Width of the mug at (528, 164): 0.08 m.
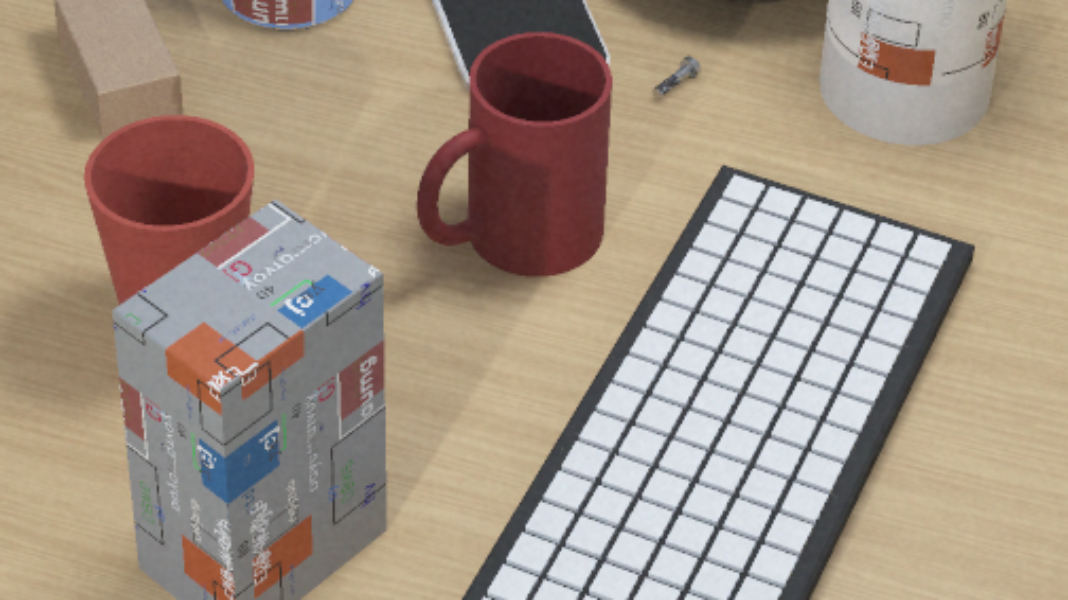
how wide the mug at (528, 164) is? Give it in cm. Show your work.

Physical span ≈ 8.0 cm (your figure)
Answer: 8.0 cm
